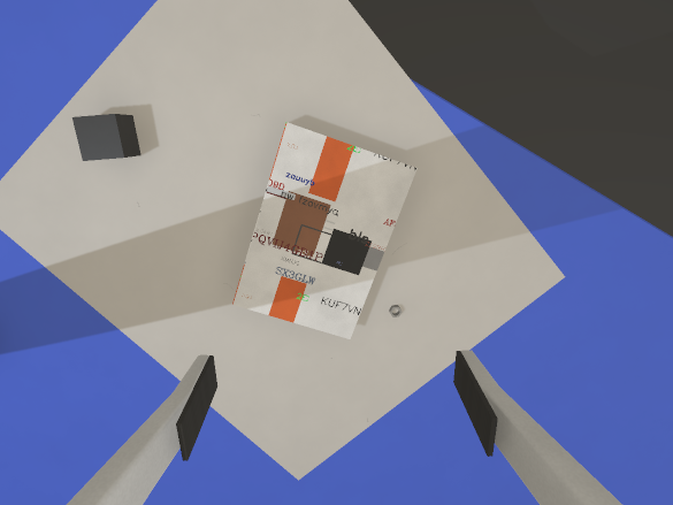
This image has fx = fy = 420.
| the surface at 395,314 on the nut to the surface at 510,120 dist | 835 millimetres |
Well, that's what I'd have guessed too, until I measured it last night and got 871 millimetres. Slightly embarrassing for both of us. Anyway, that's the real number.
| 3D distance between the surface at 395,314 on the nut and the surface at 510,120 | 871 millimetres |
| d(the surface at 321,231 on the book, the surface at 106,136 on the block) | 236 millimetres |
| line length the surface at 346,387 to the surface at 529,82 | 994 millimetres |
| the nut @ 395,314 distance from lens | 518 millimetres |
